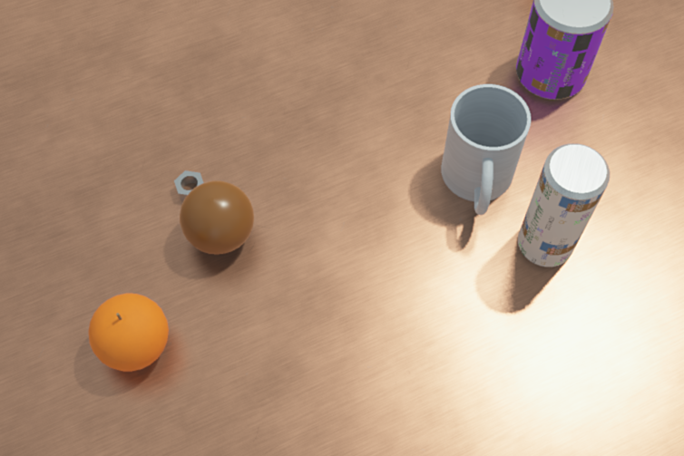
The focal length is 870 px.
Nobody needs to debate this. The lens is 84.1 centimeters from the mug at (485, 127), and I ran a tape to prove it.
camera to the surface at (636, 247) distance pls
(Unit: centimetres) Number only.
81
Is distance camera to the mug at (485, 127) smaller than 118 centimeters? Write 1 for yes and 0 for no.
1
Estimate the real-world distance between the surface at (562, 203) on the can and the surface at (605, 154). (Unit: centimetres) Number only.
18.9
